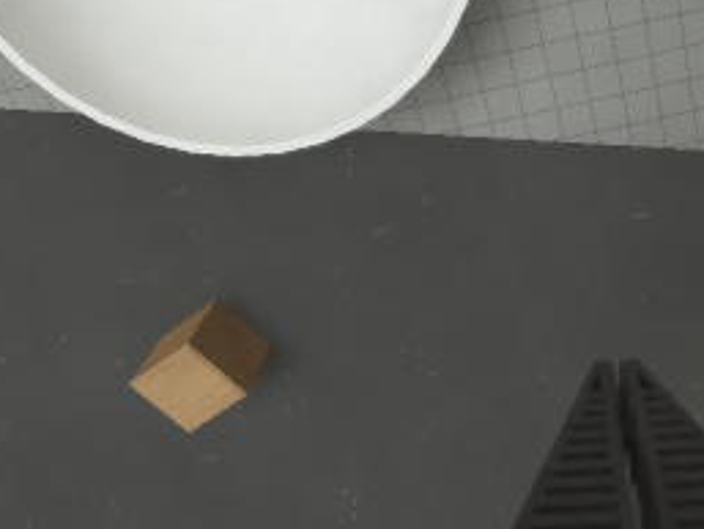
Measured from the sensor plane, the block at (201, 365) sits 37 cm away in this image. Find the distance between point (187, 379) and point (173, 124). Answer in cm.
Straight line: 13.1 centimeters.
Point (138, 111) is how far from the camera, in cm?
Depth: 29.4 centimeters.
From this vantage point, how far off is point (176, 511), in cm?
The depth is 47.9 centimeters.
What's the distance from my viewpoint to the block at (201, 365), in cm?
The camera is 37 centimeters from the block at (201, 365).
